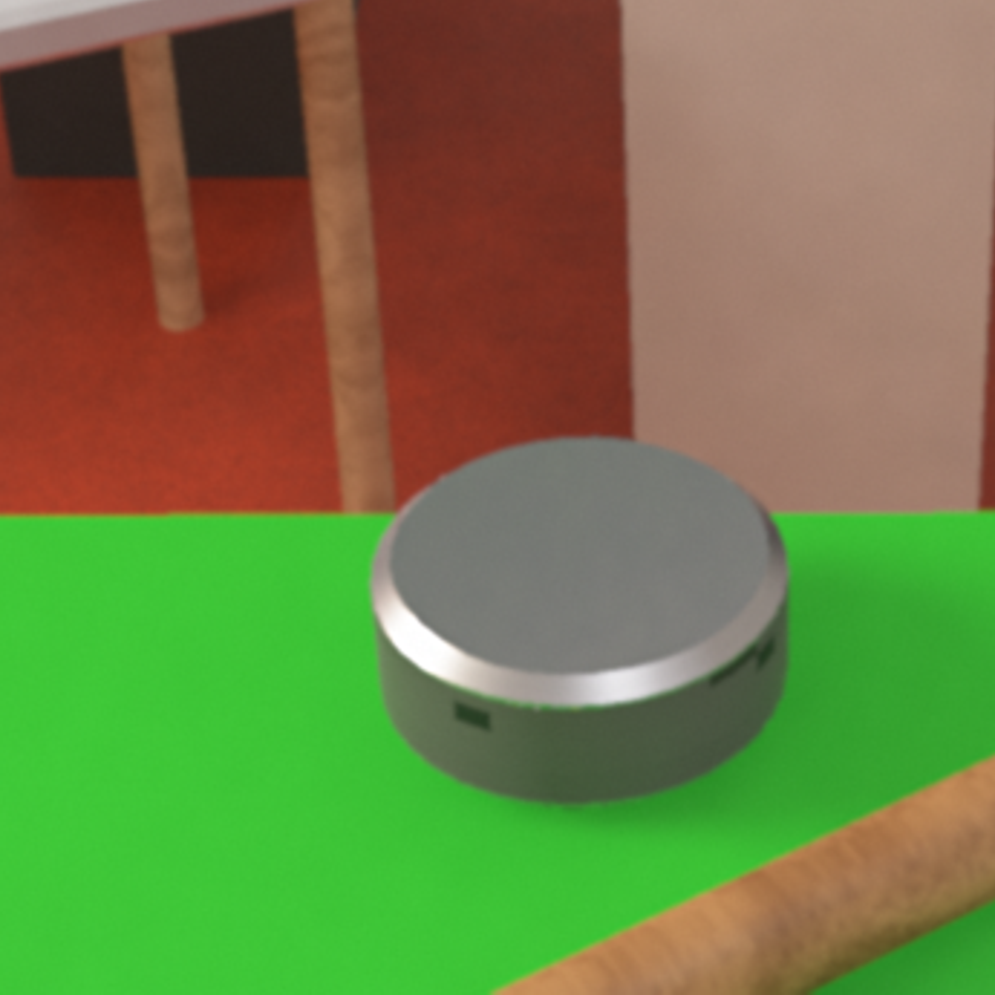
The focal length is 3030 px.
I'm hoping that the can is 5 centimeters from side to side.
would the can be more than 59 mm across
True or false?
True

